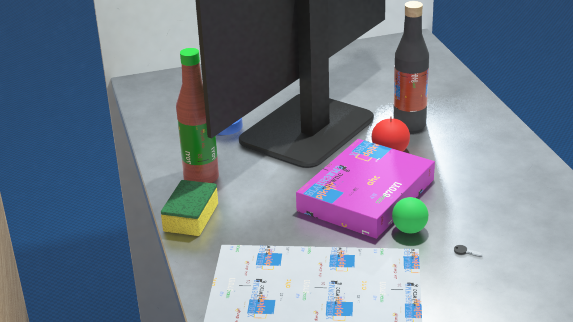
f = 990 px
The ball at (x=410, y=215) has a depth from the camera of 1.5m.
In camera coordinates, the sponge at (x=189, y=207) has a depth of 1.5m.
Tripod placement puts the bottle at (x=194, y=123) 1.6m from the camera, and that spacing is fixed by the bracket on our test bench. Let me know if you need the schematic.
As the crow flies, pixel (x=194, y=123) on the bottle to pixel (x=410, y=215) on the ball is 0.4m.
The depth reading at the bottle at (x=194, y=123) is 1.6m.
